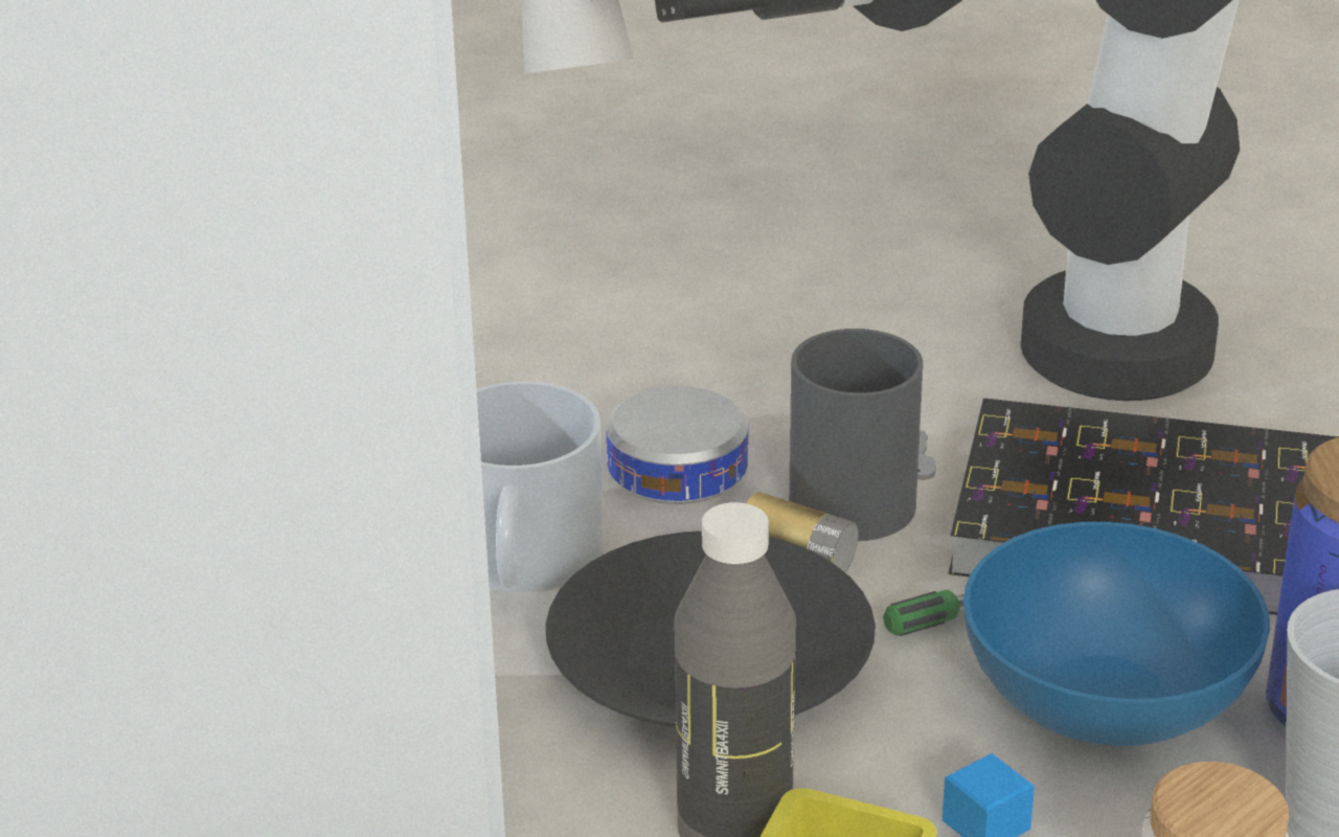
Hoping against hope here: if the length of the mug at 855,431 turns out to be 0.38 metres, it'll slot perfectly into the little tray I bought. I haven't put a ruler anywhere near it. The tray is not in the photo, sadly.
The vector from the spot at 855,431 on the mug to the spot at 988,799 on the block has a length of 0.269 metres.
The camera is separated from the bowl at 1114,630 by 1.311 metres.
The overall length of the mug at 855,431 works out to 0.113 metres.
